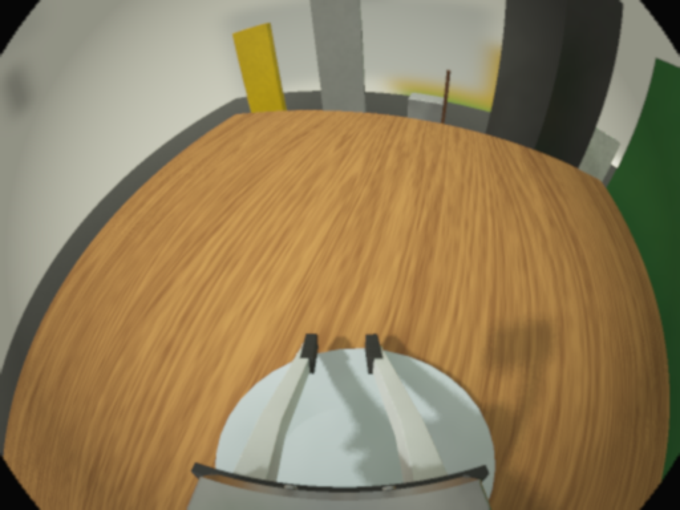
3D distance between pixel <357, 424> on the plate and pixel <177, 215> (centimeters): 39.2
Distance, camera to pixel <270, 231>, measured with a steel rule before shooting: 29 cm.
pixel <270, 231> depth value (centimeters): 29
